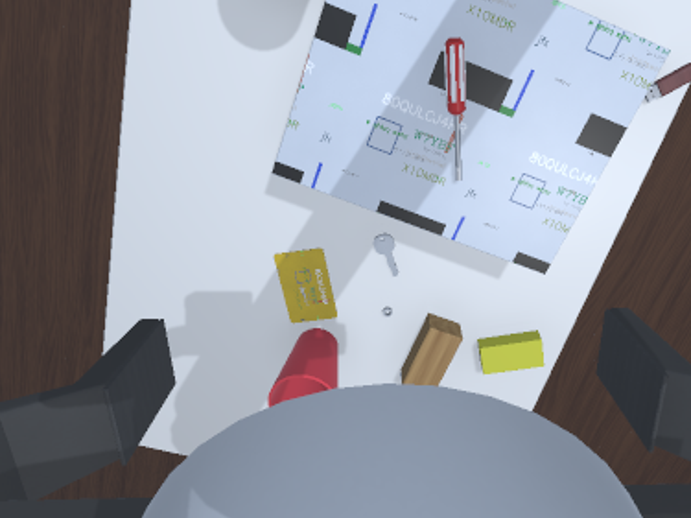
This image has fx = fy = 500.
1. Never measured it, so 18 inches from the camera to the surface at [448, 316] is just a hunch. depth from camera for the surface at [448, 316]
About 21.6 inches.
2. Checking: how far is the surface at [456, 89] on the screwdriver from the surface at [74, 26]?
Just about 52.3 inches.
